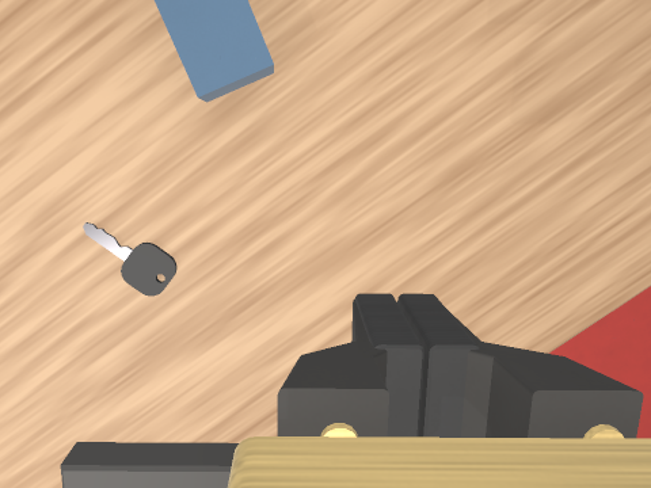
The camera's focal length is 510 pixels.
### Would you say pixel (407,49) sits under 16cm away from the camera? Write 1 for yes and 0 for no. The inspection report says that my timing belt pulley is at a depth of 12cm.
0

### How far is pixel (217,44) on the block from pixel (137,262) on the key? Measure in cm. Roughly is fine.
10

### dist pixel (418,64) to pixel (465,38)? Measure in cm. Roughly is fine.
2

